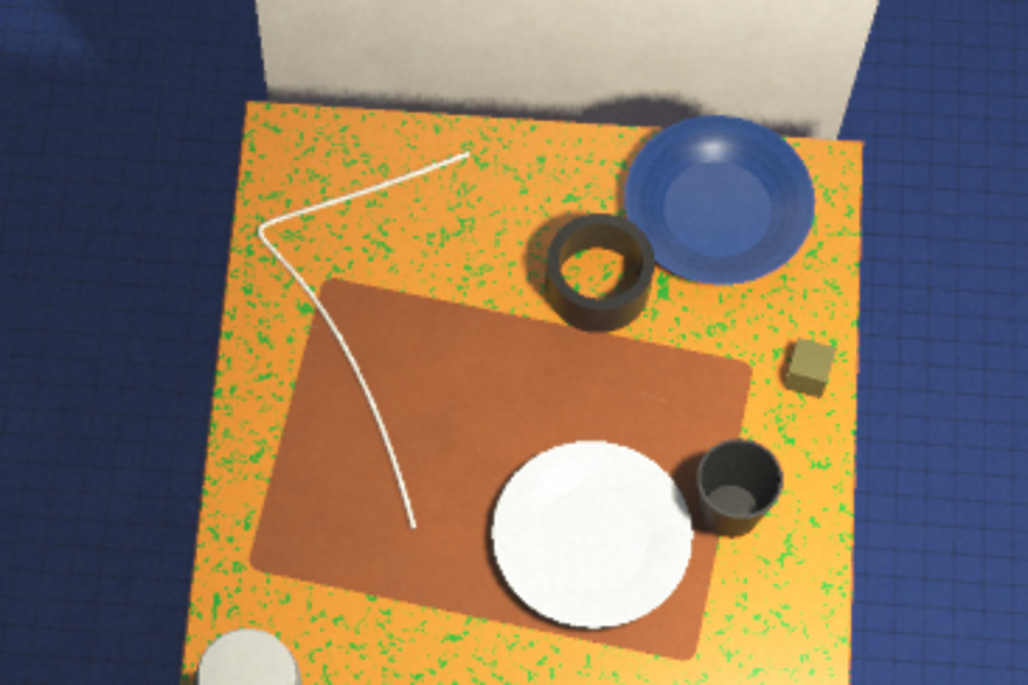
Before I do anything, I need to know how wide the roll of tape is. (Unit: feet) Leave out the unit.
0.3

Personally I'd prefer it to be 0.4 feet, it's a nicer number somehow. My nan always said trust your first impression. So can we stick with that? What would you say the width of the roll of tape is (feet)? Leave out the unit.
0.3

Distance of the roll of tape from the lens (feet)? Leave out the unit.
7.3

